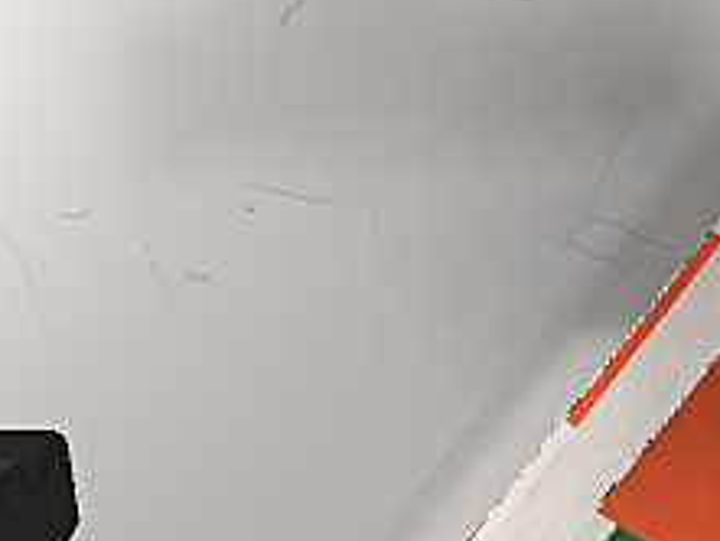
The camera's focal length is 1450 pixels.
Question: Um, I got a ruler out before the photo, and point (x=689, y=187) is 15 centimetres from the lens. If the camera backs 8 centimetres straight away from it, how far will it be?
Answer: It works out to 23 centimetres.

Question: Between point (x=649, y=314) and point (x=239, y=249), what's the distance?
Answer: Straight line: 4.3 centimetres.

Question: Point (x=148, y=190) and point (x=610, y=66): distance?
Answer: Straight line: 4.8 centimetres.

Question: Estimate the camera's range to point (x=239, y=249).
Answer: The depth is 15.2 centimetres.

